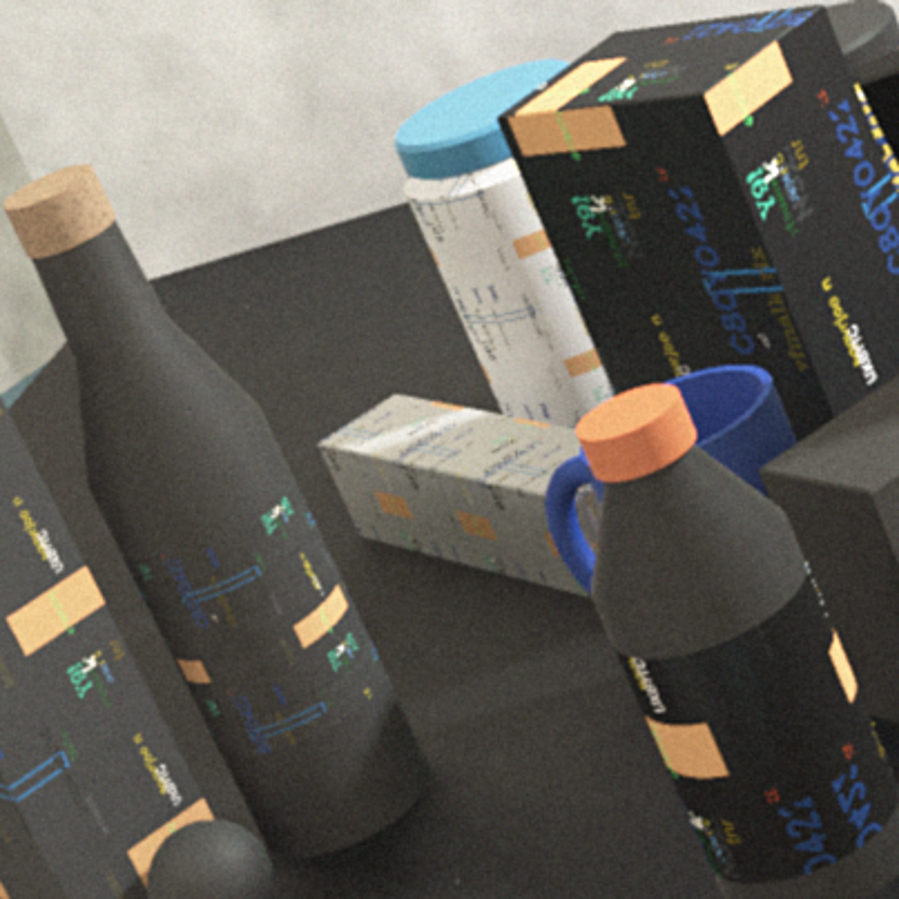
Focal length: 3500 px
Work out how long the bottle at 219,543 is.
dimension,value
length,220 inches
220 inches can't be right. It looks like about 9.2 inches.
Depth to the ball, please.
About 42.6 inches.
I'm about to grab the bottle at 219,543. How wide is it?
About 2.3 inches.
